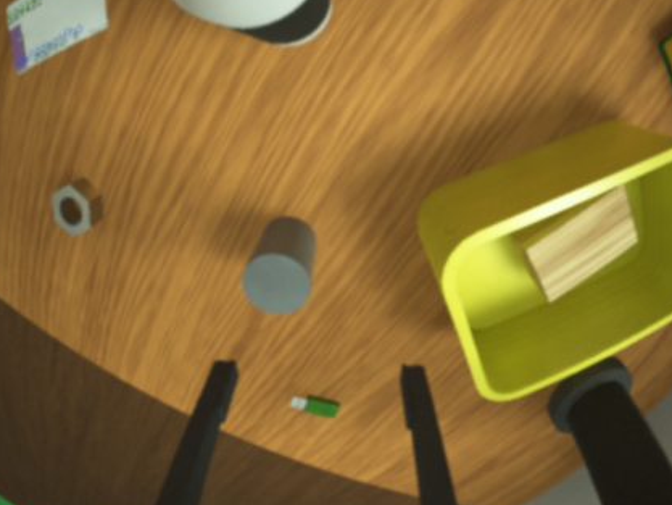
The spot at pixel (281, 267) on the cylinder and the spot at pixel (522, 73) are 17 cm apart.
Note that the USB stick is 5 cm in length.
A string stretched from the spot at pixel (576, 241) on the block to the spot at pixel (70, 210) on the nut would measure 32 cm.
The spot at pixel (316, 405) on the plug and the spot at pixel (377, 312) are 9.9 cm apart.
